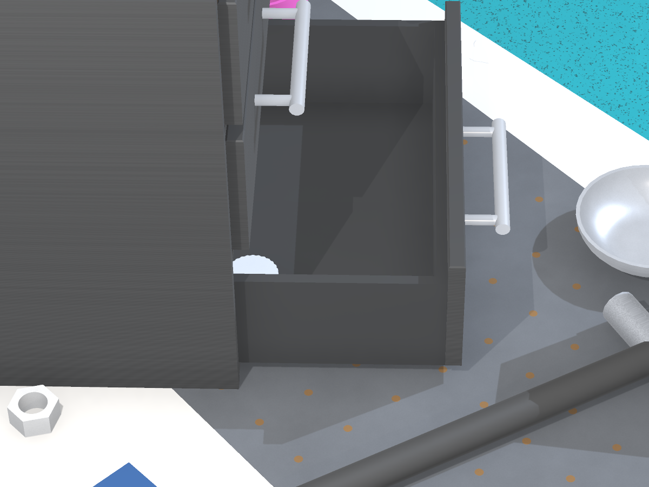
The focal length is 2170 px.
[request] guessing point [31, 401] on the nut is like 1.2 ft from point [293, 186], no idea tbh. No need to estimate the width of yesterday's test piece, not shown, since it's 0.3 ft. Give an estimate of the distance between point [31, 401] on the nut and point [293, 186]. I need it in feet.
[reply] About 0.9 ft
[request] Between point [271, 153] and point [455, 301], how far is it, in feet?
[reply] About 0.9 ft
